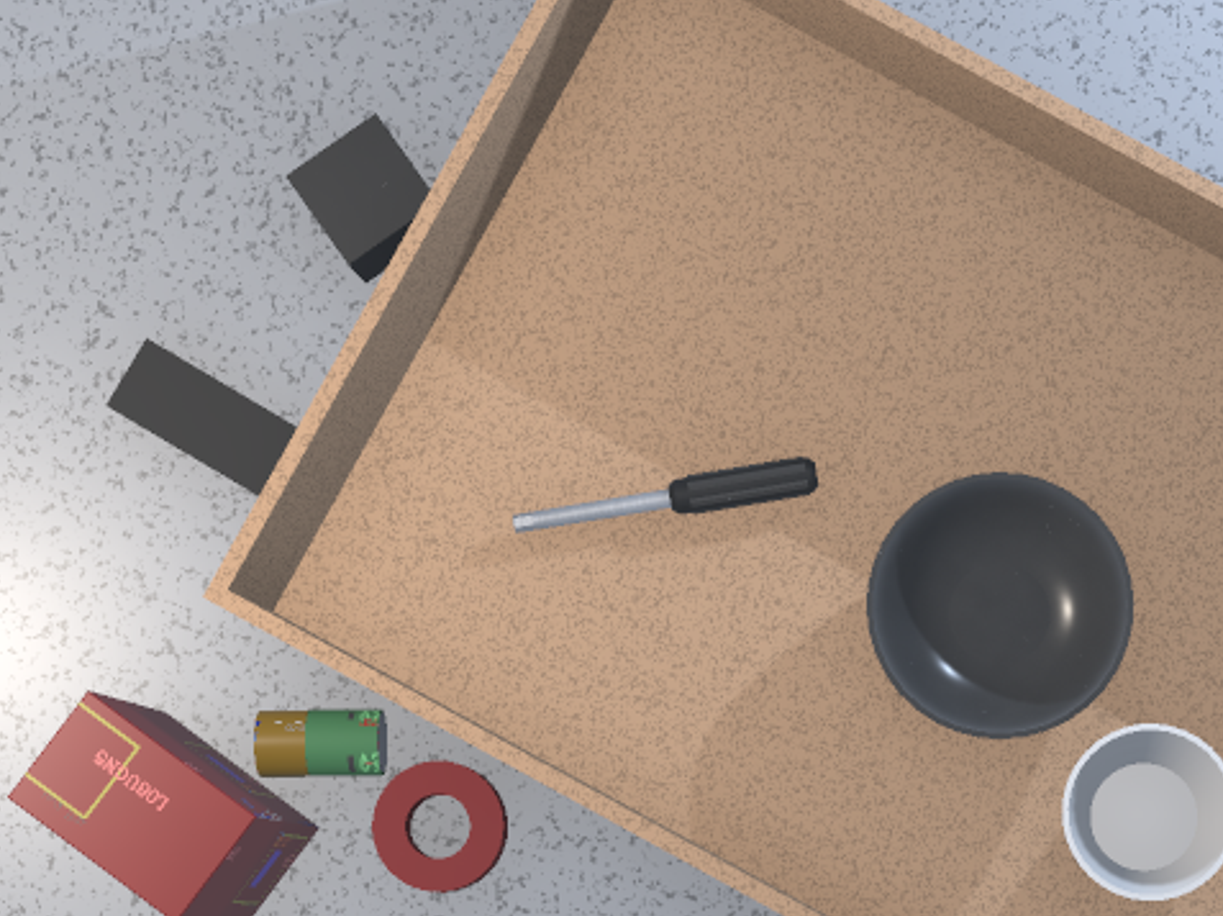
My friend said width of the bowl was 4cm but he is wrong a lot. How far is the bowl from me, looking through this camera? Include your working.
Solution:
Physical size ≈ 13.0 cm
Opposite edges: (867, 605), (1131, 605)
Size in the image = 1131 - 867 = 264 px
Focal length ≈ 3820 px
Depth = focal length · physical size / size in the image = 3820 · 13.0 / 264 = 188.1 cm
